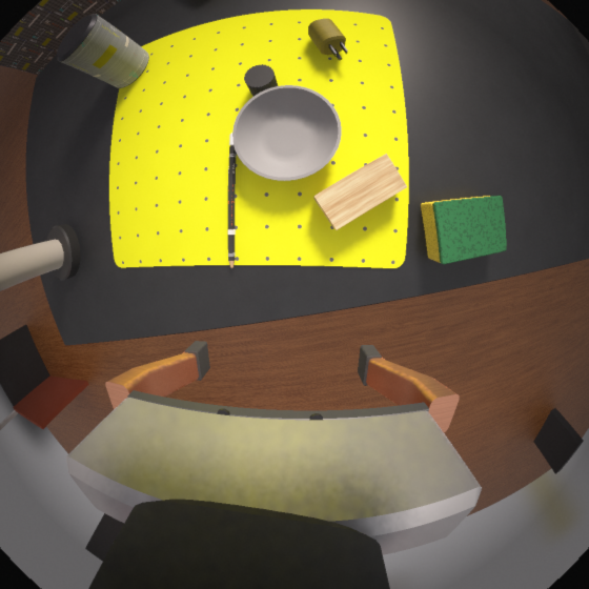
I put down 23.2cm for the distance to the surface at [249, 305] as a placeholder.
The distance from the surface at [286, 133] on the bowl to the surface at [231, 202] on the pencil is 9.1cm.
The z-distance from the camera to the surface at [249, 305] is 27.1cm.
